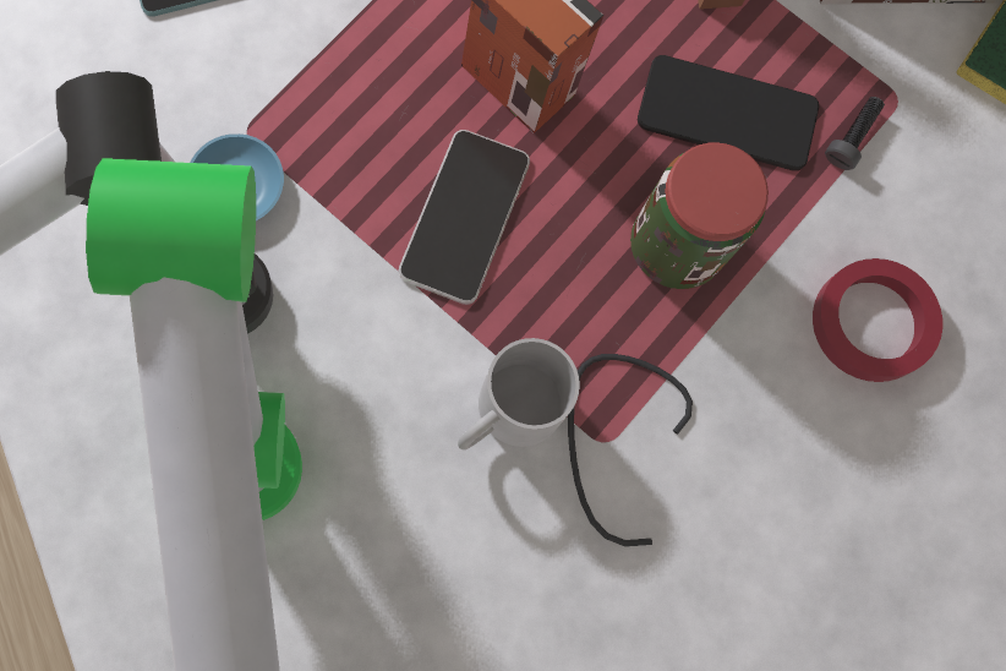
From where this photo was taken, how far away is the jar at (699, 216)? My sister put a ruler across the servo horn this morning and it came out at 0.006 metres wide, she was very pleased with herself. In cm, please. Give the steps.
Physical size ~ 8.4 cm
Opposite edges: (659, 181), (737, 250)
Apparent size = sqrt((737 - 659)**2 + (250 - 181)**2) = 104 px
Focal length ~ 1350 px
Distance from the camera = focal length * physical size / apparent size = 1350 * 8.4 / 104 = 109.0 cm
